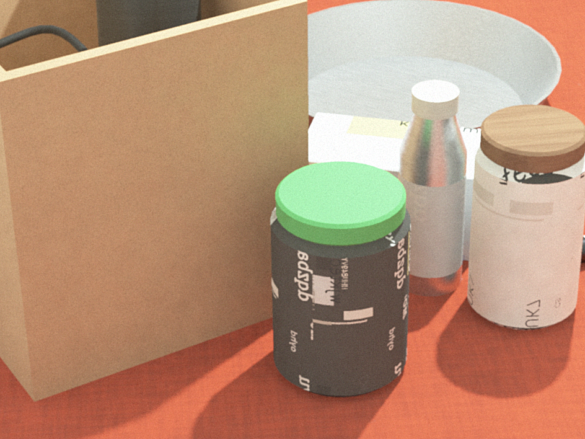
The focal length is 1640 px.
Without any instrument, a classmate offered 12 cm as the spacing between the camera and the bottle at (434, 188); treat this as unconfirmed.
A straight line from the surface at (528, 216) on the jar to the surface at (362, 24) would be 42.7 cm long.
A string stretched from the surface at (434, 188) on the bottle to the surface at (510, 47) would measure 34.1 cm.
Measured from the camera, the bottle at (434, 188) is 106.1 cm away.
